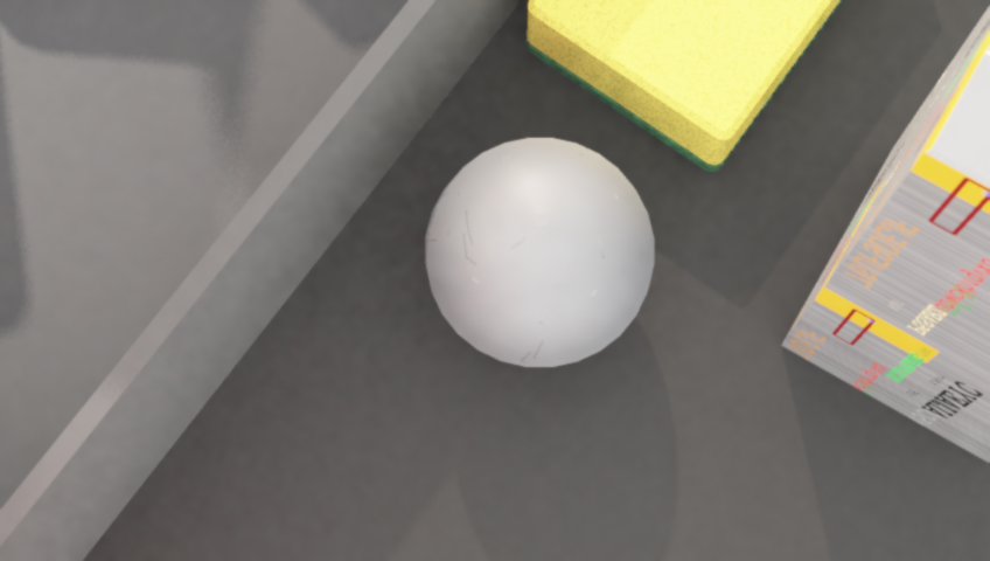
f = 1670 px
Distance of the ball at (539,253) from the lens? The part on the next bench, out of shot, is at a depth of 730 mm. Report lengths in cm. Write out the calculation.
Real span ≈ 6.5 cm
Edges: (425, 252), (653, 252)
Span in pixels = 653 - 425 = 228 px
Depth = focal length · real span / span in pixels = 1670 · 6.5 / 228 = 47.6 cm
